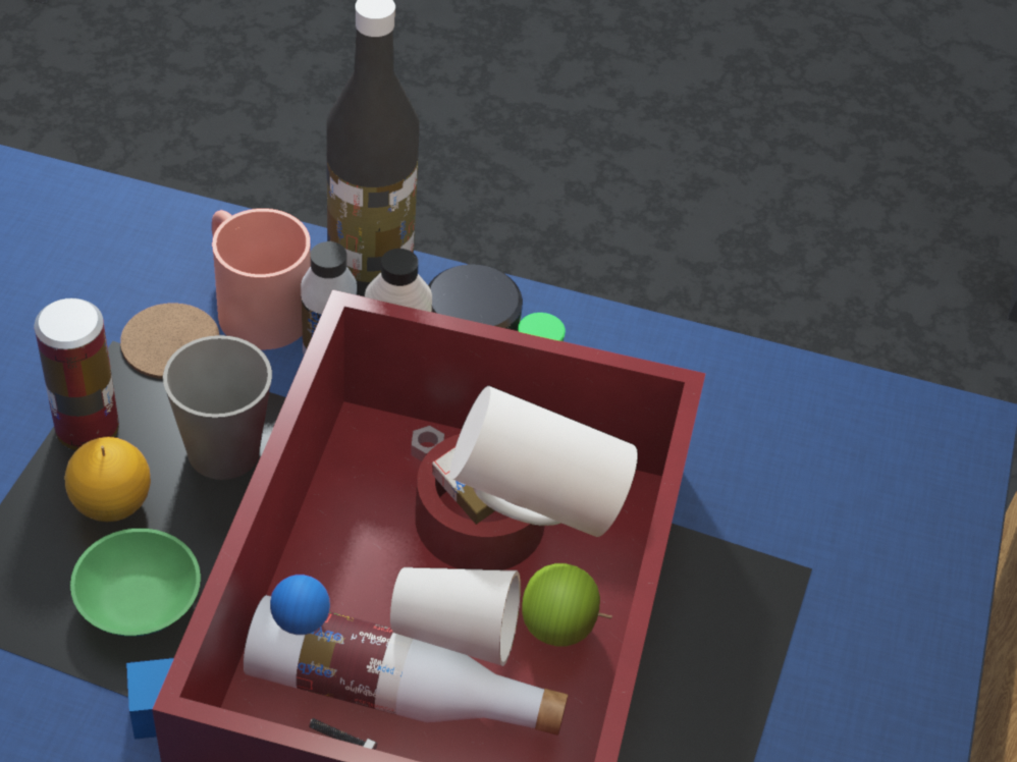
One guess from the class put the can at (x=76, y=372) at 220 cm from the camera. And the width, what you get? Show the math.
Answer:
Depth: about 135.3 cm
Edges: (45, 380), (110, 367)
Apparent size = sqrt((110 - 45)^2 + (380 - 367)^2) = 66 px
Focal length: about 1720 px
Physical size = depth * apparent size / focal length = 135.3 * 66 / 1720 = 5.2 cm
